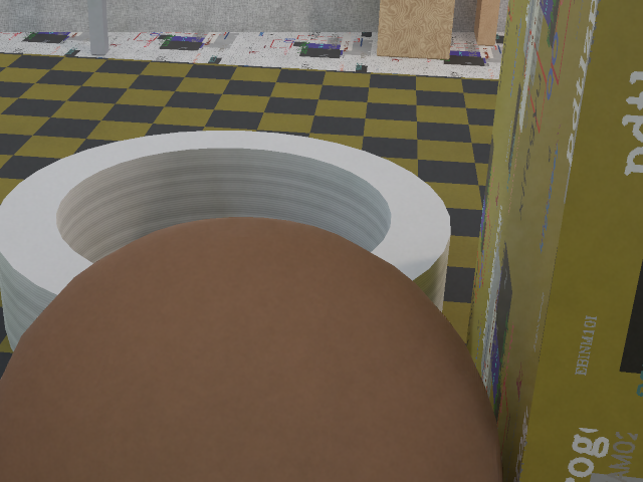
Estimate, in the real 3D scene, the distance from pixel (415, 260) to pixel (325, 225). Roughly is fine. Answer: about 6 centimeters
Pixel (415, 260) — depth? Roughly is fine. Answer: about 20 centimeters
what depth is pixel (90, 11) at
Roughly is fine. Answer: about 253 centimeters
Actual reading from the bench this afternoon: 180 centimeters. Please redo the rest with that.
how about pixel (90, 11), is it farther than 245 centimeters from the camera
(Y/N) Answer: N
